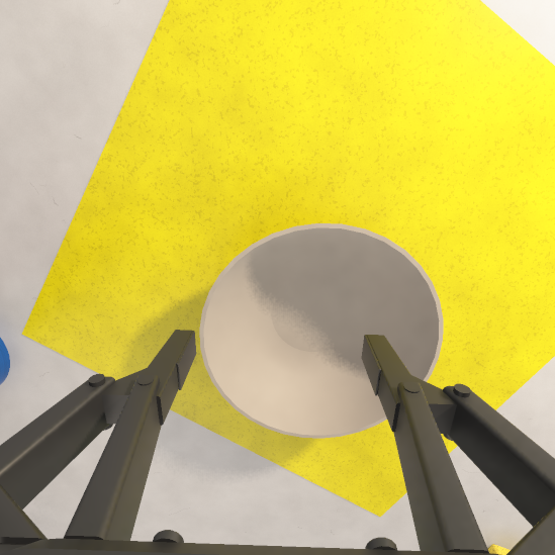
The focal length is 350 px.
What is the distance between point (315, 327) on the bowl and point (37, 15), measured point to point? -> 11.9 inches
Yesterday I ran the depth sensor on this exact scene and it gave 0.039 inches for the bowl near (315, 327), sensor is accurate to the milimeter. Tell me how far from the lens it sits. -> I think there's been a mix-up: it looks like 11.9 inches, not 0.039 inches.
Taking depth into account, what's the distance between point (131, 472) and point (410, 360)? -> 9.5 inches
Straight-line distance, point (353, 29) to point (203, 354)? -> 9.8 inches
